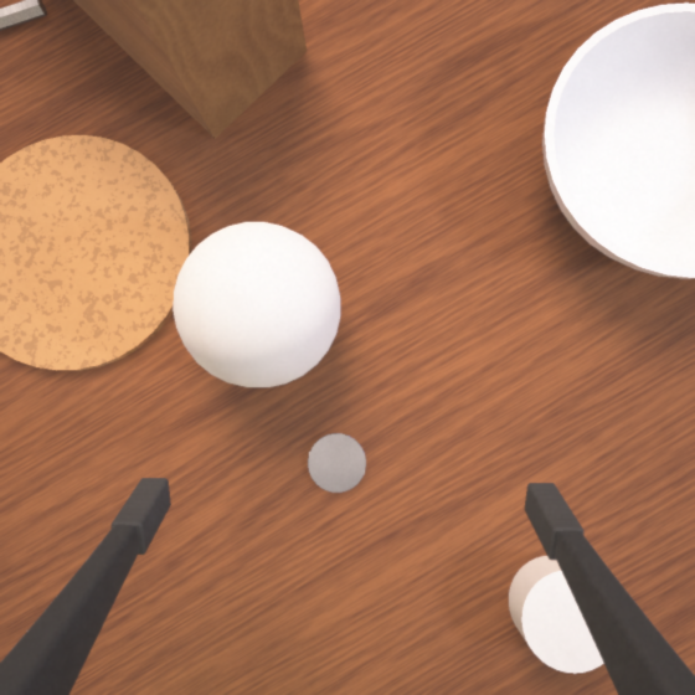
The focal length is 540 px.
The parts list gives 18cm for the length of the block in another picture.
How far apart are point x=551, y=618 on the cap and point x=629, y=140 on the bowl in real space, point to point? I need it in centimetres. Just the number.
18.1

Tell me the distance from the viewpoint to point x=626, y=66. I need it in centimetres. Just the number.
20.9

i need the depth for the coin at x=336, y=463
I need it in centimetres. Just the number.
20.8

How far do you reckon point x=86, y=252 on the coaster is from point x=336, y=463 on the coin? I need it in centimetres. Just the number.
13.1

